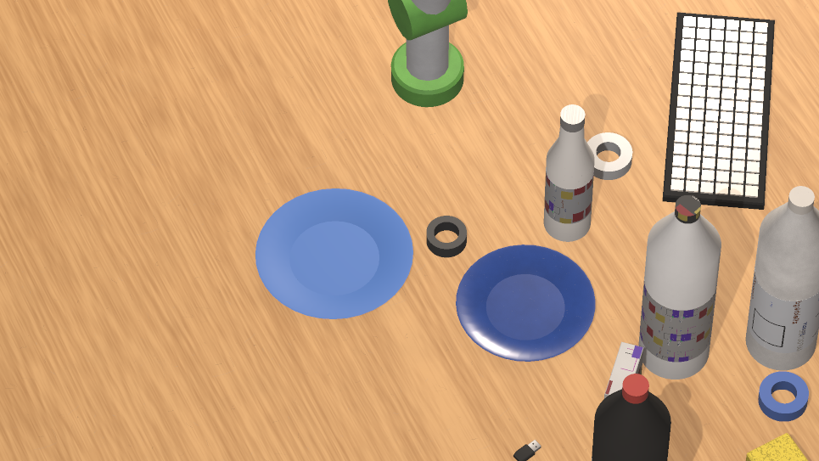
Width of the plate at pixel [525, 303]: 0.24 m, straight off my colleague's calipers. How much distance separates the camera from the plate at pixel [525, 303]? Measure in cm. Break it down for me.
Physical size: about 24.0 cm (from the question)
Opposite edges: (456, 303), (594, 303)
Size in the image = 594 - 456 = 138 px
Focal length: about 3480 px
Depth = focal length * physical size / size in the image = 3480 * 24.0 / 138 = 605.2 cm
